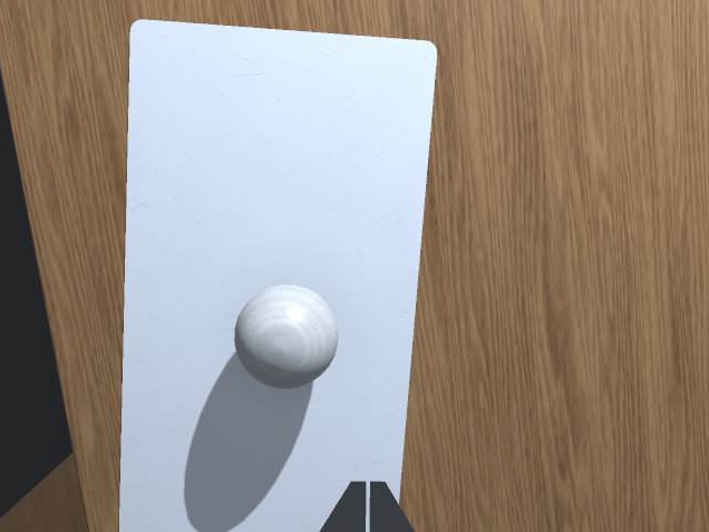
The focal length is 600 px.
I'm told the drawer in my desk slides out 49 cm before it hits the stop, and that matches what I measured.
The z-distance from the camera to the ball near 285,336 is 35.7 cm.
